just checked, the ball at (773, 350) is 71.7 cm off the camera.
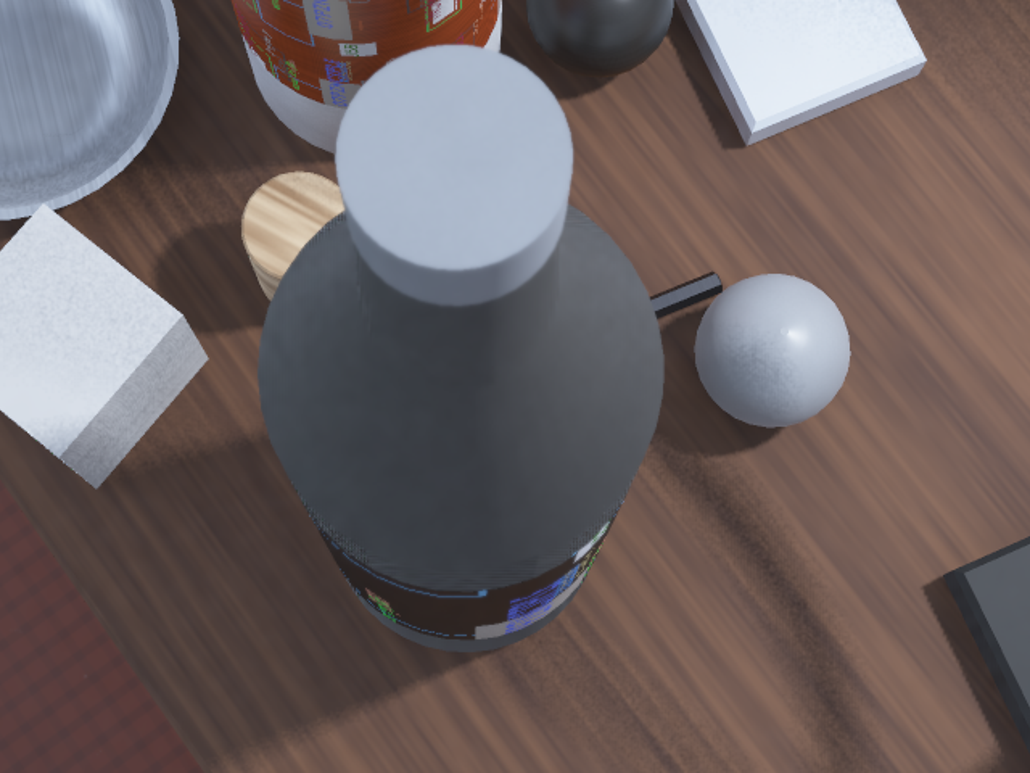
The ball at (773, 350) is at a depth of 71.7 cm.
